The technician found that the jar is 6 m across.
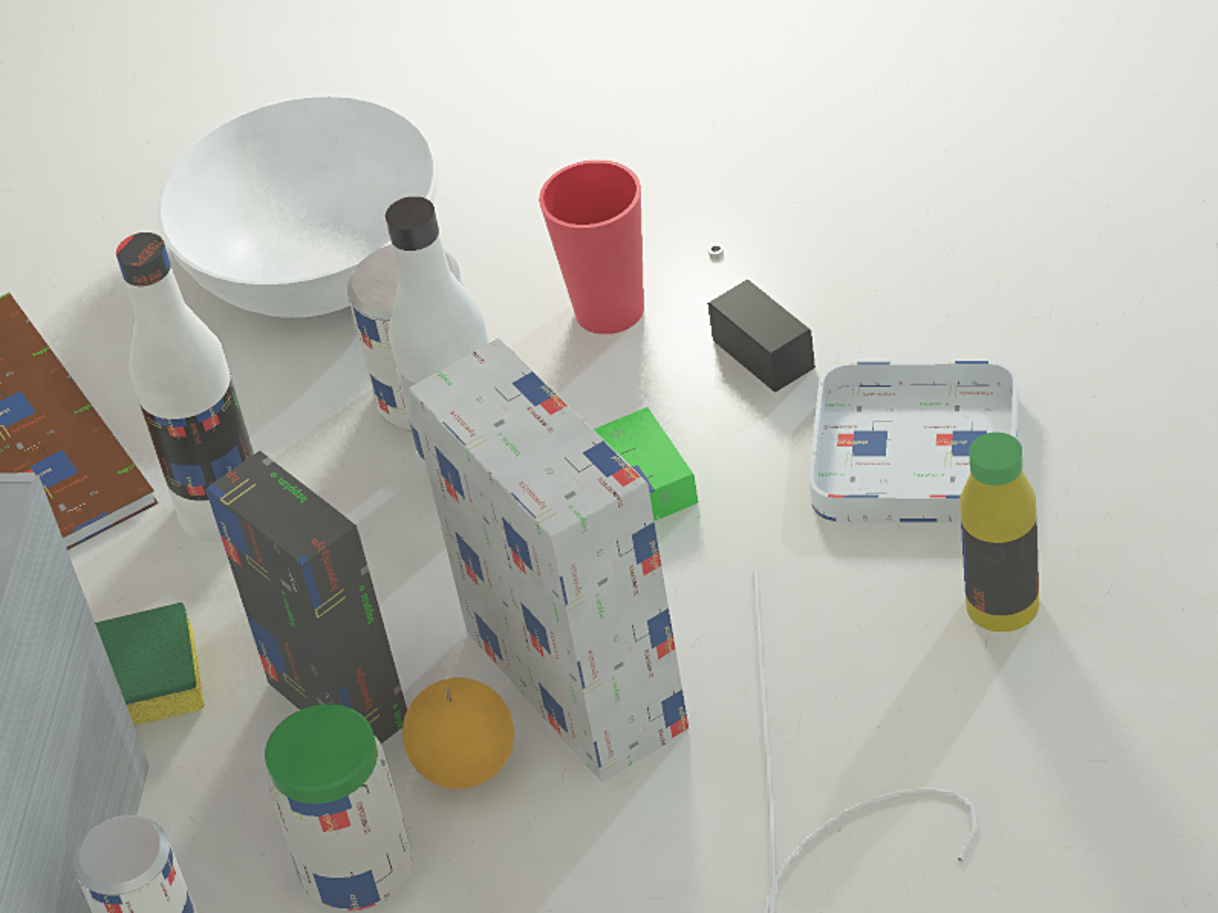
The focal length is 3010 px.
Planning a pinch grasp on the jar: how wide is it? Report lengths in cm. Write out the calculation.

6 m can't be right, so I'll go by the picture.
Depth ≈ 168.6 cm
Opposite edges: (281, 826), (393, 789)
Span in the image = √((393 - 281)² + (826 - 789)²) = 118 px
Real span = depth × span in the image / focal length = 168.6 × 118 / 3010 = 6.6 cm
